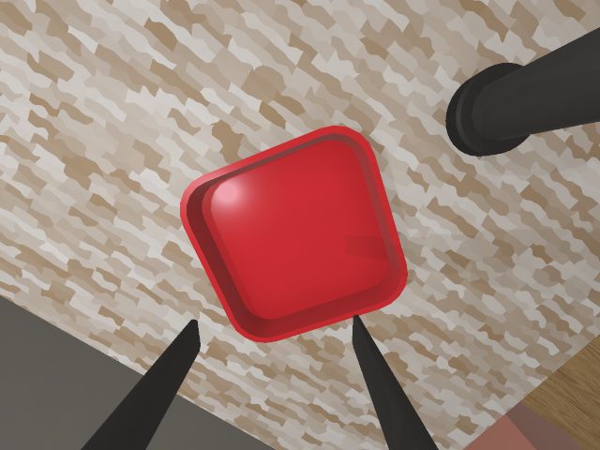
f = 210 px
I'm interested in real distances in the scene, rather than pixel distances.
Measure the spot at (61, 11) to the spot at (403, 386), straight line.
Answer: 25 in
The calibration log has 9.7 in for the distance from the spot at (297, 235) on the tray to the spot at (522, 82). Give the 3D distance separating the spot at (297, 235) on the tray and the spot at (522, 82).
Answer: 9.7 in
